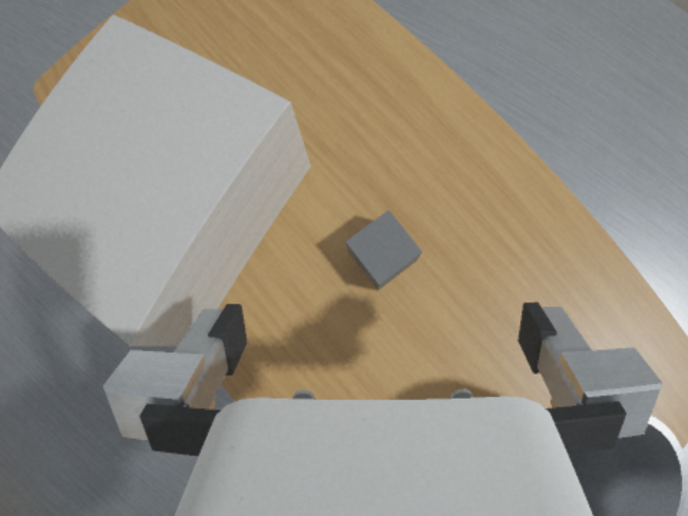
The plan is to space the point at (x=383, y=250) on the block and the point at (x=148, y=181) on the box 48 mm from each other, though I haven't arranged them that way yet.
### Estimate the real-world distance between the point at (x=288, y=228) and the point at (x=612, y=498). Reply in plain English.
Straight-line distance, the point at (x=288, y=228) to the point at (x=612, y=498): 224 mm.

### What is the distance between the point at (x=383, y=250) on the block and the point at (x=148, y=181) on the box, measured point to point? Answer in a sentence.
The segment joining the point at (x=383, y=250) on the block and the point at (x=148, y=181) on the box has a length of 114 mm.

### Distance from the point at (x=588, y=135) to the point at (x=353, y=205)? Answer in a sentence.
The direct distance between the point at (x=353, y=205) and the point at (x=588, y=135) works out to 156 mm.

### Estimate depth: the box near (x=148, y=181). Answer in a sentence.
Measured from the camera, the box near (x=148, y=181) is 188 mm away.

